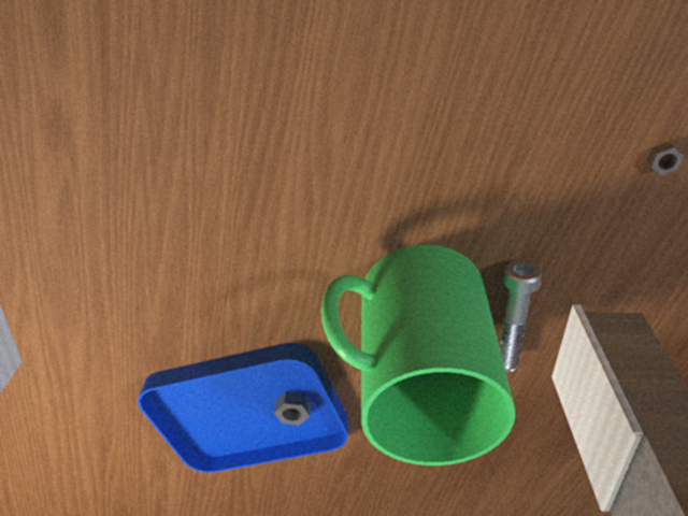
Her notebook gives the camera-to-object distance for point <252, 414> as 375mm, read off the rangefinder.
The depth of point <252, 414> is 375mm.
